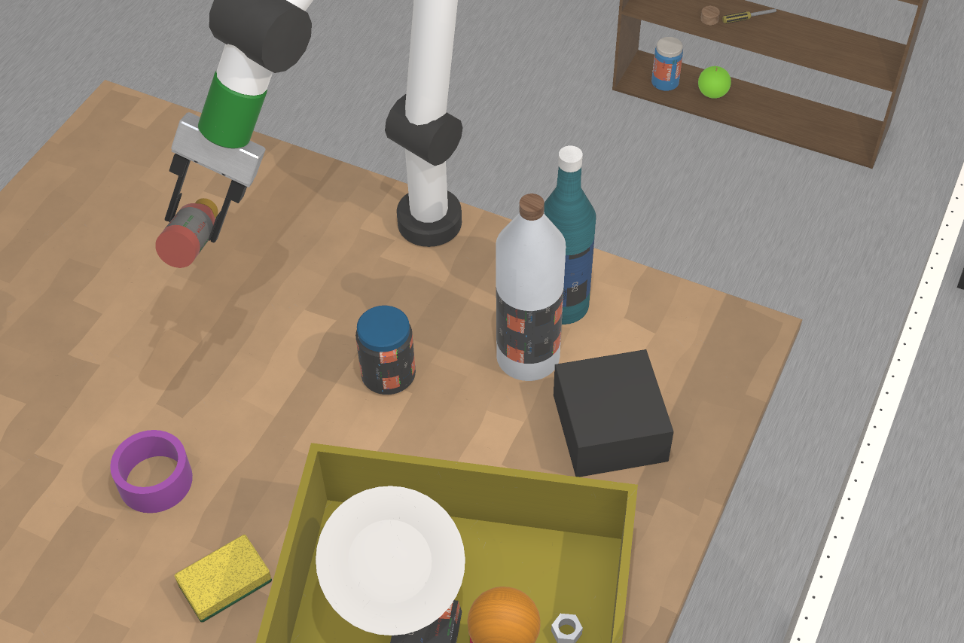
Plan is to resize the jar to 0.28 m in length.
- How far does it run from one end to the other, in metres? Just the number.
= 0.12
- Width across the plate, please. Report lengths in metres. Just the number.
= 0.17
